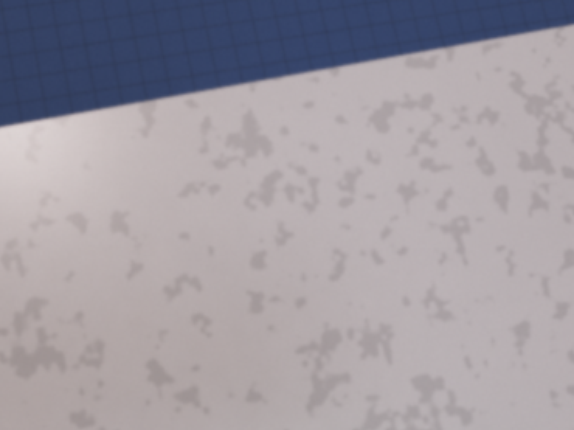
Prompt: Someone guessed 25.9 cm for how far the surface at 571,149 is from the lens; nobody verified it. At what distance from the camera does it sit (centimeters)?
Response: 25 cm.

